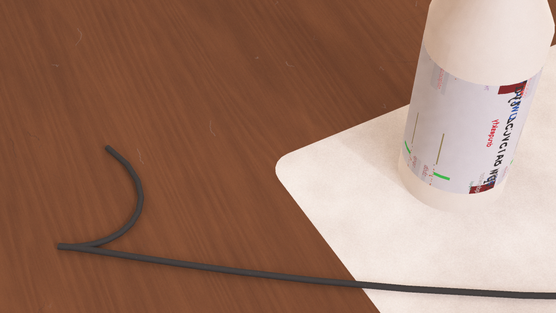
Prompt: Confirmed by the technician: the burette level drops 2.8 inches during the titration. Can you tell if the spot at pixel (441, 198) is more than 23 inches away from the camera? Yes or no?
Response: no

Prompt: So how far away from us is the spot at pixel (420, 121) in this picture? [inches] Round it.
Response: 18

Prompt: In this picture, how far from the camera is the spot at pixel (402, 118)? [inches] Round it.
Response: 21

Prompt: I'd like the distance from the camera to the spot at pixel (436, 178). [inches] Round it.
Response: 18

